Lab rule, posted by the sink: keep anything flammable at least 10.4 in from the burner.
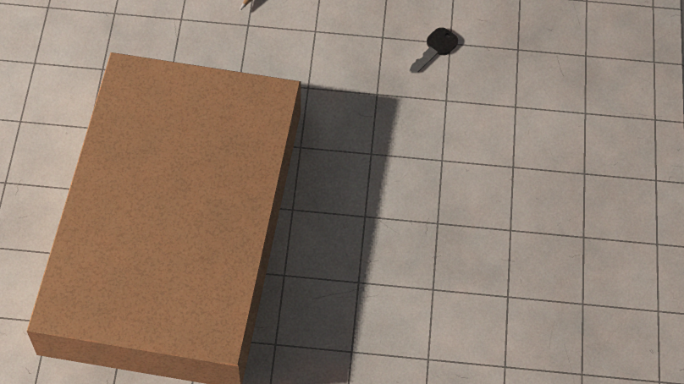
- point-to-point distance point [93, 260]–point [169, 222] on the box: 2.2 in
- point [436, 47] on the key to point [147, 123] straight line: 8.8 in
